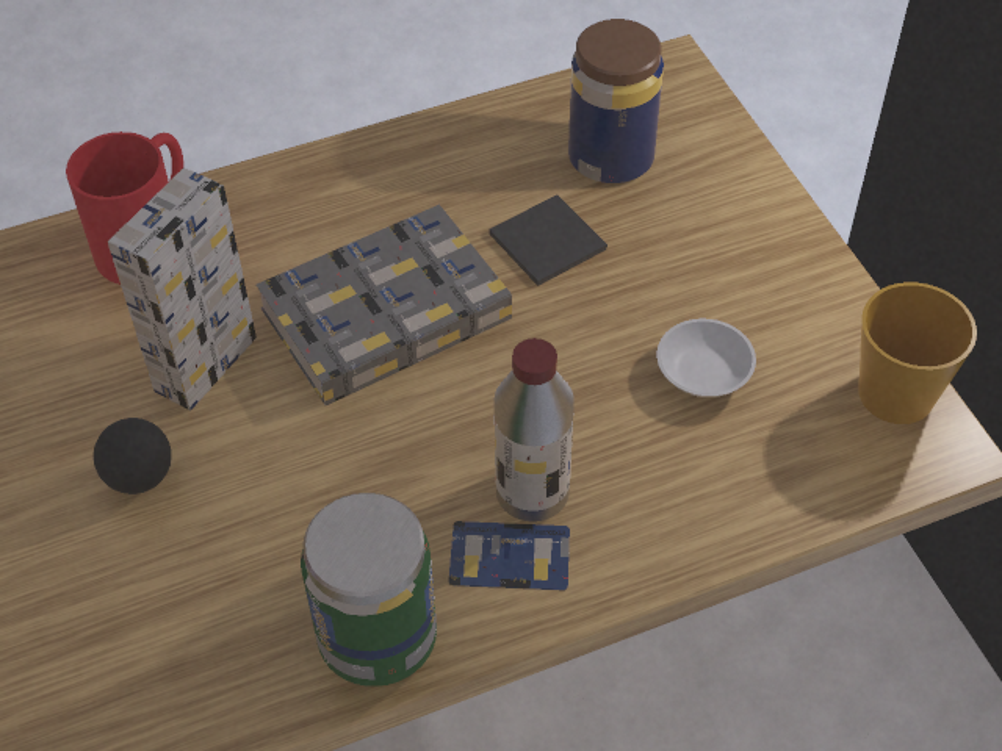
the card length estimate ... 8.4 cm
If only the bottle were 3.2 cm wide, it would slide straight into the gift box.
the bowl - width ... 7.6 cm
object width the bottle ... 5.3 cm
